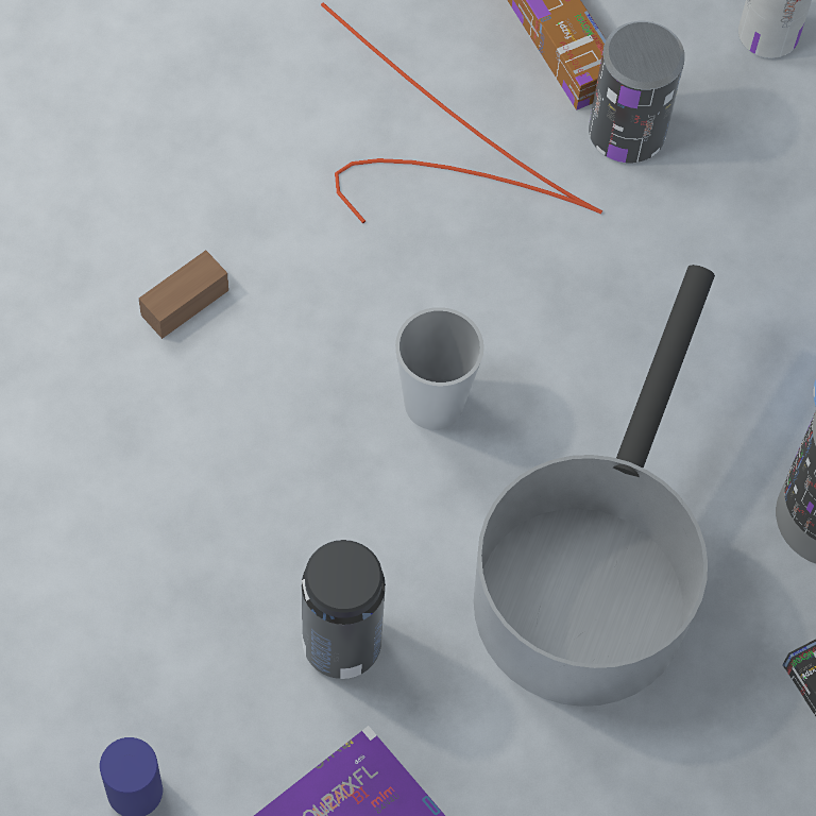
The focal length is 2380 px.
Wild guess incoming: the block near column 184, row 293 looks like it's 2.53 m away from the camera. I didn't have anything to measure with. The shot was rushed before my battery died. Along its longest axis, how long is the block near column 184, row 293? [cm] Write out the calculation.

Depth ≈ 194.2 cm
Edges: (146, 321), (221, 267)
Size in pixels = √((221 - 146)² + (321 - 267)²) = 92 px
True size = depth × size in pixels / focal length = 194.2 × 92 / 2380 = 7.5 cm
